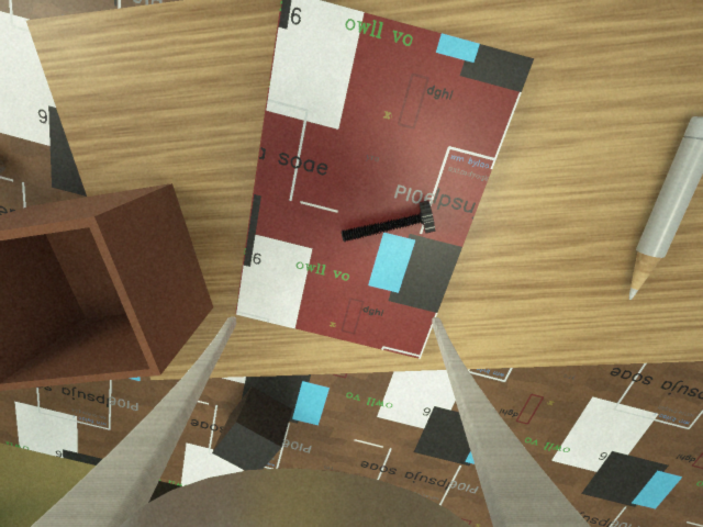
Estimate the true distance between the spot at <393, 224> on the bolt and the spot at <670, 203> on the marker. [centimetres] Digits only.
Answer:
16.2
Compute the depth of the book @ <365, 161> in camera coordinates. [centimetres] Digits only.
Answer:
24.1
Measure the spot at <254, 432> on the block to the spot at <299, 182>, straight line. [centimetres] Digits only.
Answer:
18.4
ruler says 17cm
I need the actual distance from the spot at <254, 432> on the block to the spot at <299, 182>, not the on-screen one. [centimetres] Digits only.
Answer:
17
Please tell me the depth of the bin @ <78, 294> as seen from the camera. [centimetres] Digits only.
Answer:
27.5
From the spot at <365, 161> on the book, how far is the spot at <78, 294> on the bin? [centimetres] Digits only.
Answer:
21.6
